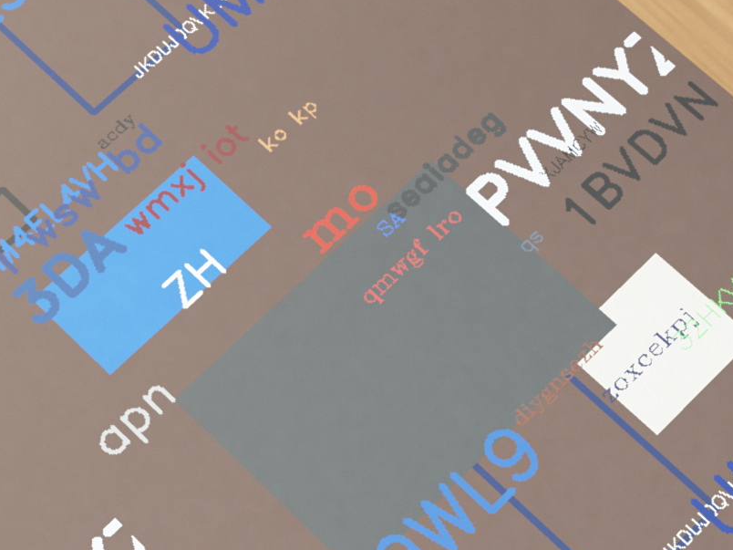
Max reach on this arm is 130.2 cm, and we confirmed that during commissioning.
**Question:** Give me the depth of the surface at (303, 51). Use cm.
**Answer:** Maybe 43.9 centimeters.

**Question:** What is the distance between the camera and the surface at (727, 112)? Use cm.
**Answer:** That's 43.3 centimeters.

